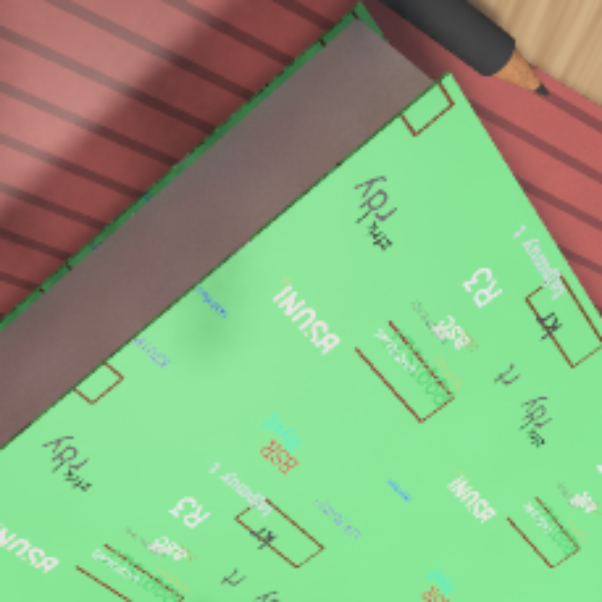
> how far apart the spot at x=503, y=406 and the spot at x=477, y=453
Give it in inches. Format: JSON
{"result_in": 0.5}
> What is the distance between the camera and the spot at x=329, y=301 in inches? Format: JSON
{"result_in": 7.4}
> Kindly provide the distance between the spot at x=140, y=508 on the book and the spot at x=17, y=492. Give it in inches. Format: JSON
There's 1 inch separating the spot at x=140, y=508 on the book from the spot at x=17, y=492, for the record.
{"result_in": 1}
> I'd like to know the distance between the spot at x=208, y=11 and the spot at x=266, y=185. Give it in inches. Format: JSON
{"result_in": 1.3}
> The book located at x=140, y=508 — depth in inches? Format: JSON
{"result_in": 8}
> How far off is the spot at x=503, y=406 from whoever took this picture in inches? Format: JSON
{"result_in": 8.8}
